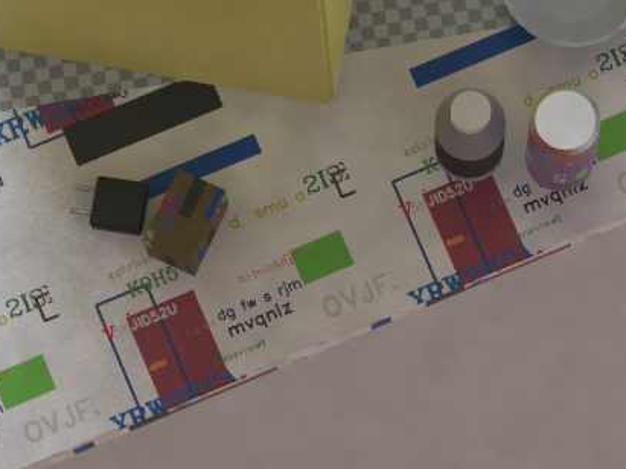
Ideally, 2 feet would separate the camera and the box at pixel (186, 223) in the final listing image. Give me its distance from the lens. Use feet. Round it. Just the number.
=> 10
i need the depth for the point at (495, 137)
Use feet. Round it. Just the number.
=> 10
